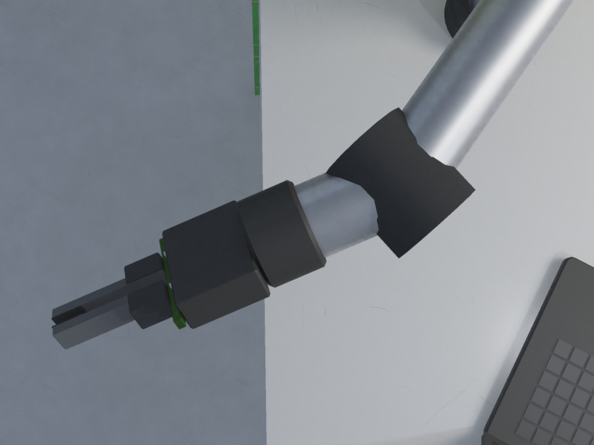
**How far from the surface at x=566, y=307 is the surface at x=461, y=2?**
~0.353m.

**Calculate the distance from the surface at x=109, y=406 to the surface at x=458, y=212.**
~0.957m.

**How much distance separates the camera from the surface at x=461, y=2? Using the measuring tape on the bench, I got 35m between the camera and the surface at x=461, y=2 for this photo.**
It looks closer to 0.918m, so I'd double-check that 35m.

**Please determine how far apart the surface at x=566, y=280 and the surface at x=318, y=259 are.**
~0.424m.

